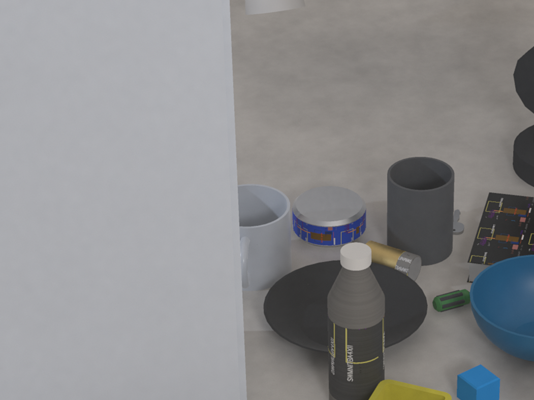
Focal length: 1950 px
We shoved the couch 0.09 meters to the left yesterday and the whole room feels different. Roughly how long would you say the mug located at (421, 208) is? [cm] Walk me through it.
Distance ≈ 219.4 cm
Opposite edges: (420, 256), (421, 157)
Span in pixels = sqrt((421 - 420)^2 + (256 - 157)^2) = 99 px
Physical span = distance * span in pixels / focal length = 219.4 * 99 / 1950 = 11.1 cm
